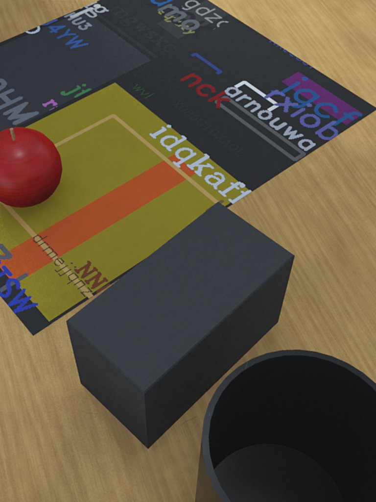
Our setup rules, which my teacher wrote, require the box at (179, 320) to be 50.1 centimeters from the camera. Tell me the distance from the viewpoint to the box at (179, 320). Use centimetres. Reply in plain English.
The distance between the lens and the box at (179, 320) is 36.1cm.

